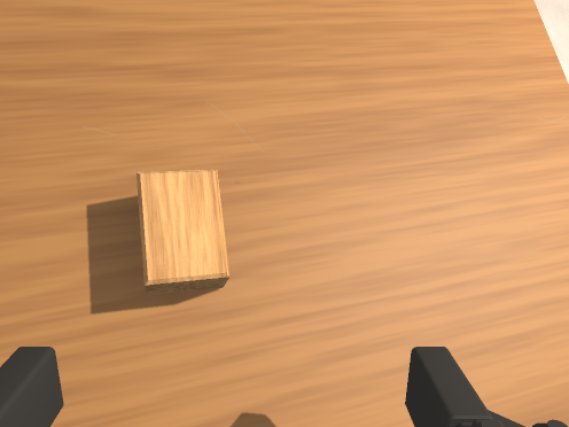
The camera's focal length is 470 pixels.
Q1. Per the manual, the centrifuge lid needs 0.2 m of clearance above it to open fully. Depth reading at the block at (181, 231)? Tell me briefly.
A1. 0.16 m from the camera.

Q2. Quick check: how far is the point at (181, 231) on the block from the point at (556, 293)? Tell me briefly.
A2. Straight line: 0.18 m.

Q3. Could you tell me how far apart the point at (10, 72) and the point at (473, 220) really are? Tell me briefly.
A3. They're about 0.21 m apart.

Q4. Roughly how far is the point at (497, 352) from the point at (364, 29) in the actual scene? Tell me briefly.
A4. That's roughly 0.17 m.

